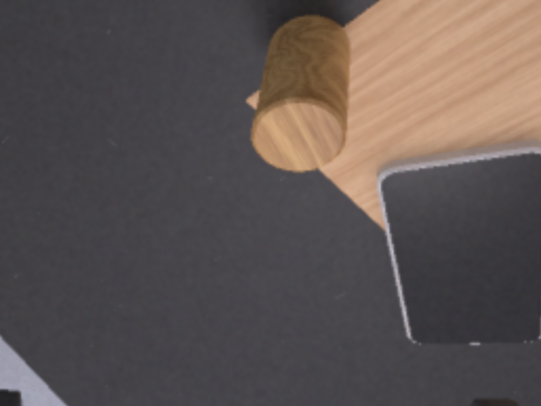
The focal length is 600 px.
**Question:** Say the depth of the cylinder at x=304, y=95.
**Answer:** 22.5 cm.

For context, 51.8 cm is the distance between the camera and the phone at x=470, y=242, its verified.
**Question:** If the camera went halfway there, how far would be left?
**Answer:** 25.9 cm.

